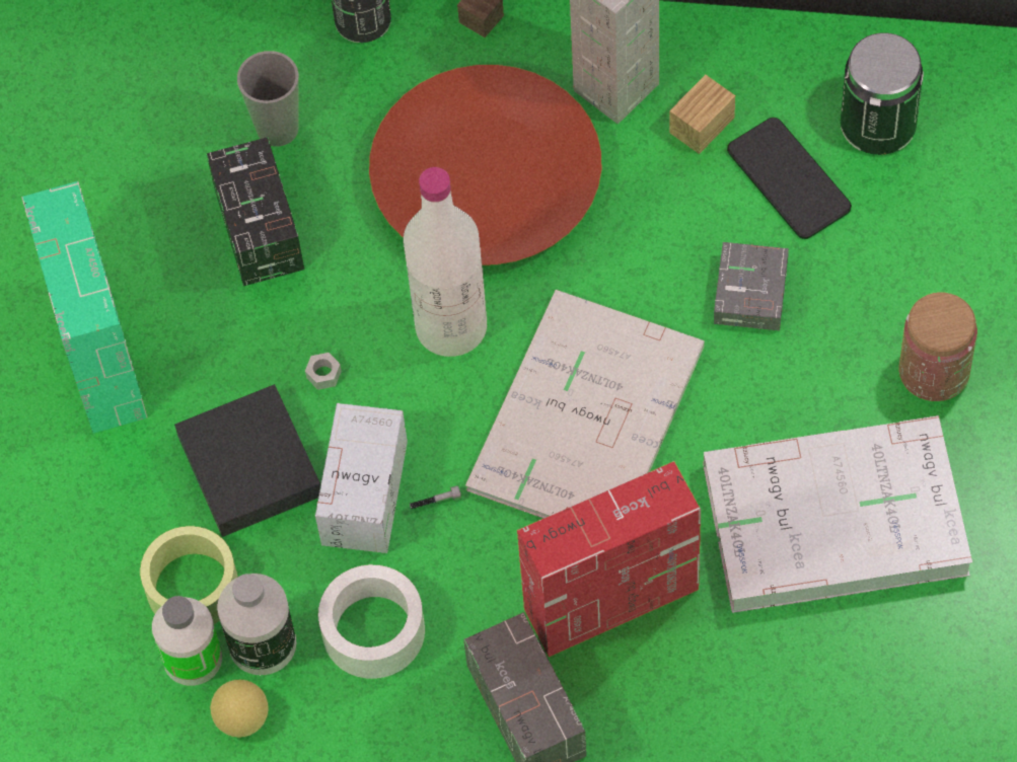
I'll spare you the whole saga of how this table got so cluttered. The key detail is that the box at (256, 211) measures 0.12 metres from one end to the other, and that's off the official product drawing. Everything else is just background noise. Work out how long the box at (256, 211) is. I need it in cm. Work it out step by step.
True size ≈ 12.0 cm (as stated)
So the length is 12.0 cm.
